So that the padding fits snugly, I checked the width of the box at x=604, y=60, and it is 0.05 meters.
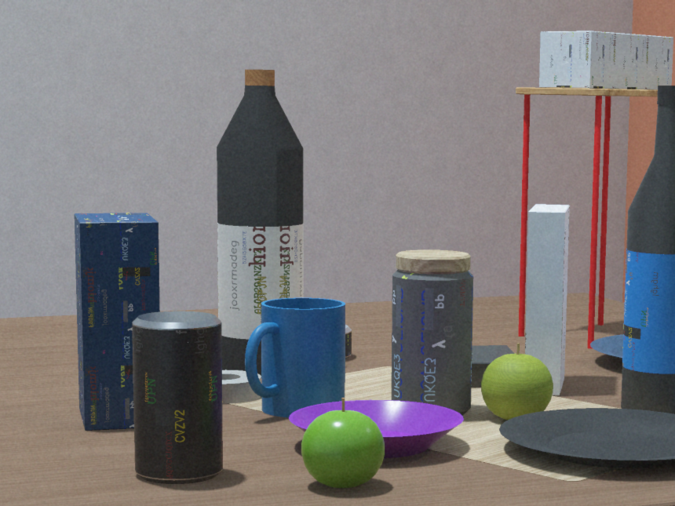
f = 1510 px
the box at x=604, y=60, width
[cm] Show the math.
Real size = 5.0 cm (as stated)
Answer: 5.0 cm
